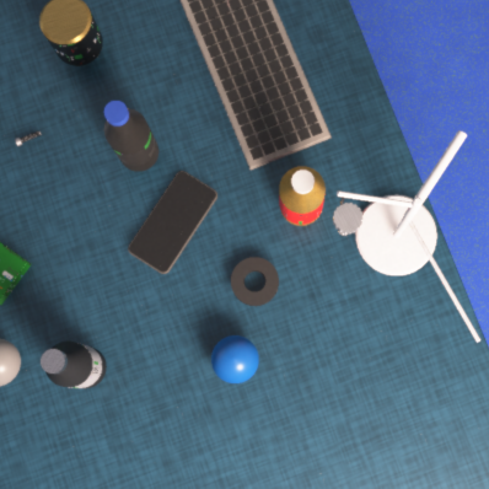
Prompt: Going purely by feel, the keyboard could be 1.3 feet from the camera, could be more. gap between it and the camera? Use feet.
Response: ~5.5 feet

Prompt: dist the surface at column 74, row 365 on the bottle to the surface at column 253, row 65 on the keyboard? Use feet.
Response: ~1.7 feet

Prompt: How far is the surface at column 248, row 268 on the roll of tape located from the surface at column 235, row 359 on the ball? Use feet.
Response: ~0.5 feet

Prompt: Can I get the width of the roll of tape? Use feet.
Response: ~0.2 feet

